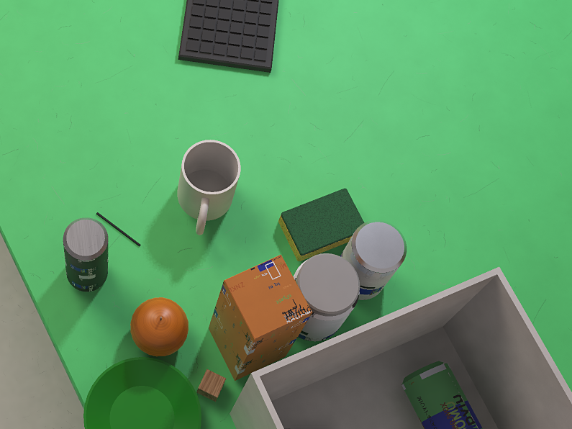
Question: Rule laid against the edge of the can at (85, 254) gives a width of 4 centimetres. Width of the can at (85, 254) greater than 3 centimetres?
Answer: yes

